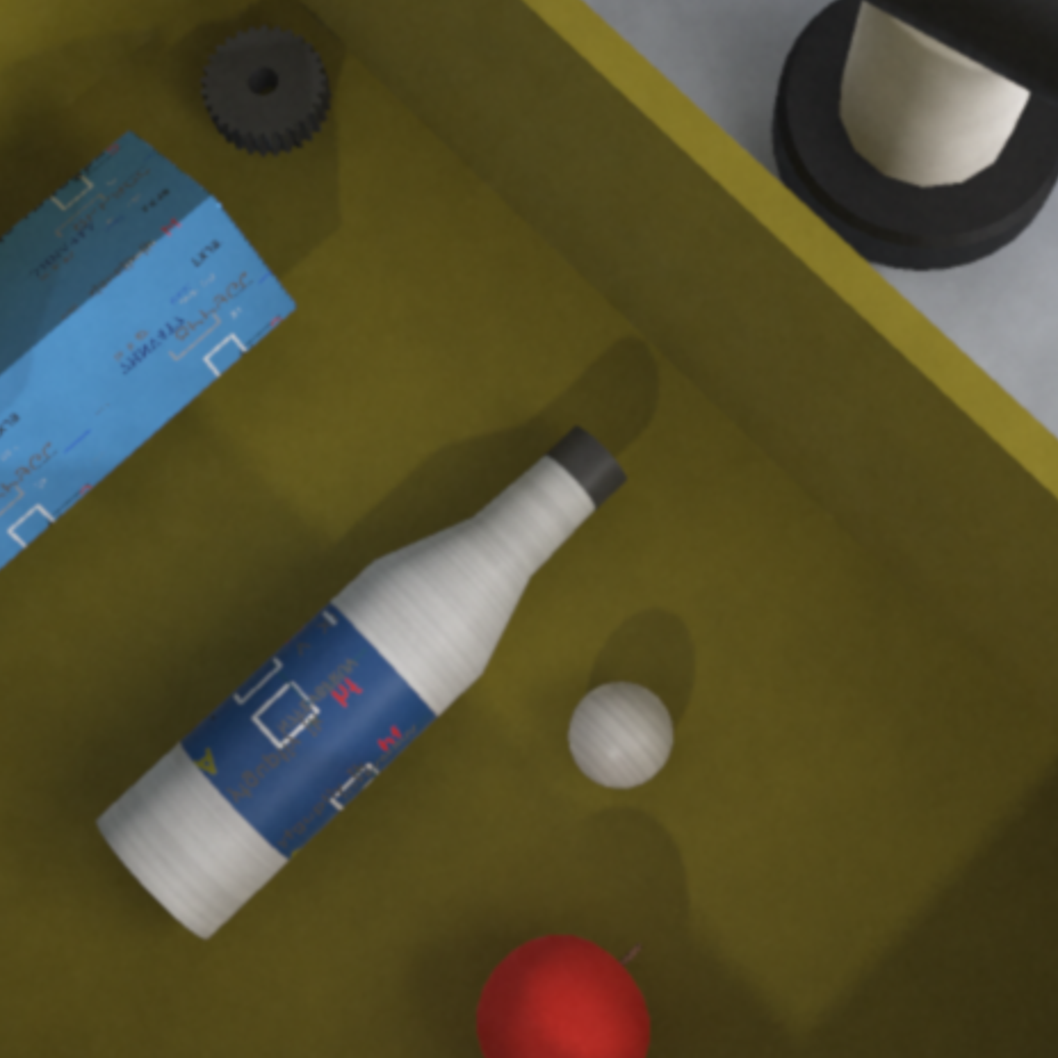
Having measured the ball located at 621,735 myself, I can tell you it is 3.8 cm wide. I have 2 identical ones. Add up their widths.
7.6 cm
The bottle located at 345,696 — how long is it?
About 22.9 cm
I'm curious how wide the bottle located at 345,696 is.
About 5.8 cm
